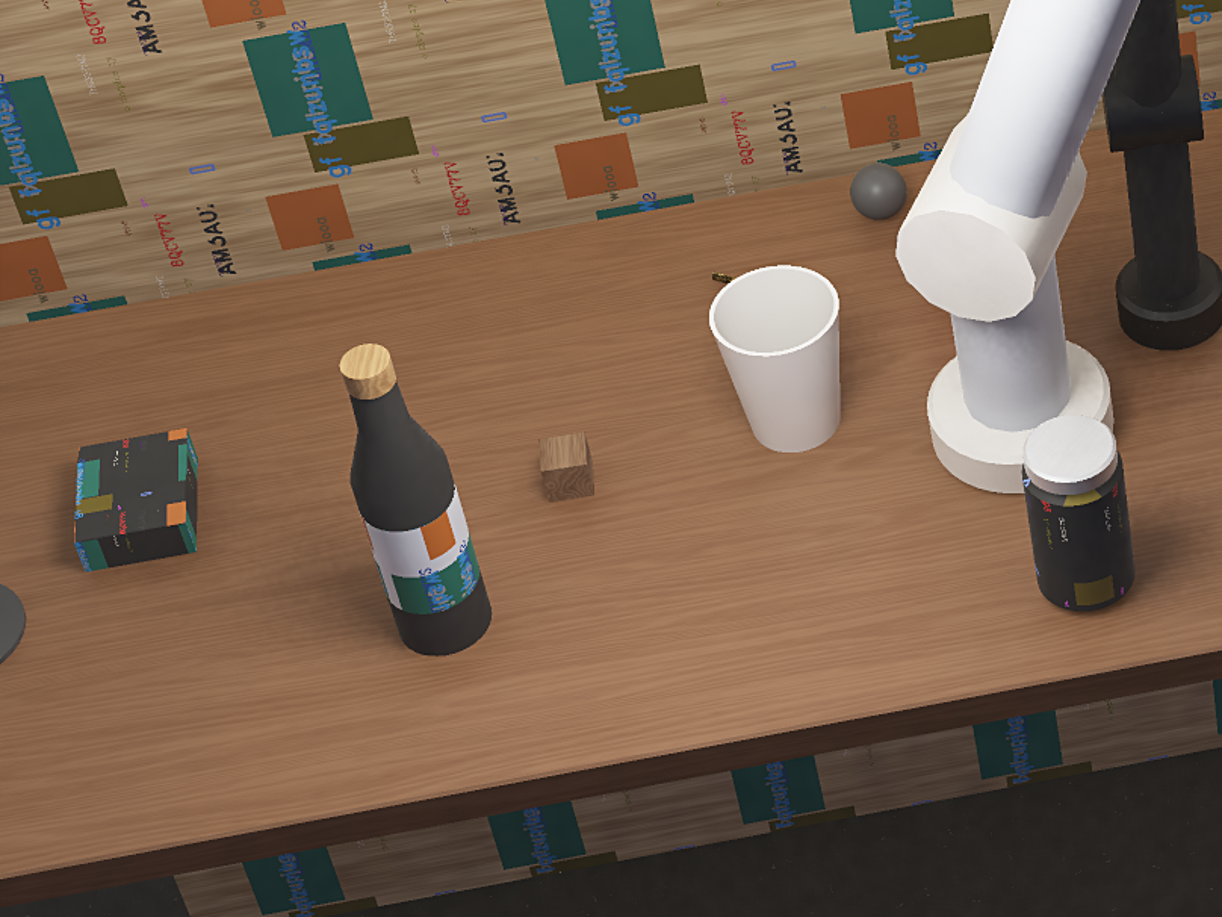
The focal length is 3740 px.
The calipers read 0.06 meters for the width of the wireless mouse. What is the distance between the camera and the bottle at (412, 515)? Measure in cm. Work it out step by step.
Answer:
True size ≈ 5.9 cm
Edge pixels: (360, 513), (454, 485)
Apparent size = sqrt((454 - 360)^2 + (513 - 485)^2) = 98 px
Depth = focal length * true size / apparent size = 3740 * 5.9 / 98 = 225.2 cm
